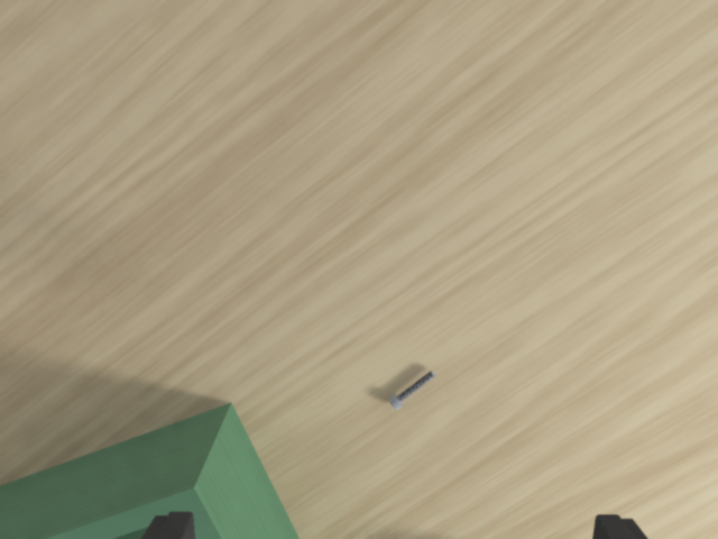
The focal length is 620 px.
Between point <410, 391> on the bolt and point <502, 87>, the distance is 0.114 m.
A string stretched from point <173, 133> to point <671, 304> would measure 0.189 m.
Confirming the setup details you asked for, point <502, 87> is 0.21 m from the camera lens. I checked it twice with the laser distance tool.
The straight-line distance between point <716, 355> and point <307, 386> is 0.157 m.
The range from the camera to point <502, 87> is 0.21 m.
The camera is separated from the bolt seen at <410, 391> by 0.238 m.
